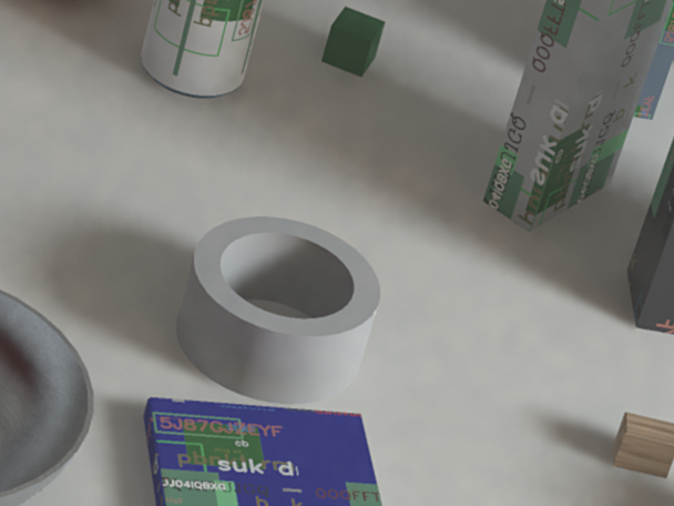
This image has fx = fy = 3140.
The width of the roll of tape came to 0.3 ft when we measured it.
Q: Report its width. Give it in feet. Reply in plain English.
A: The true width of the roll of tape is 0.3 ft.
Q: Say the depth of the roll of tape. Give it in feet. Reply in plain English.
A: The distance between the lens and the roll of tape is 4.9 ft.
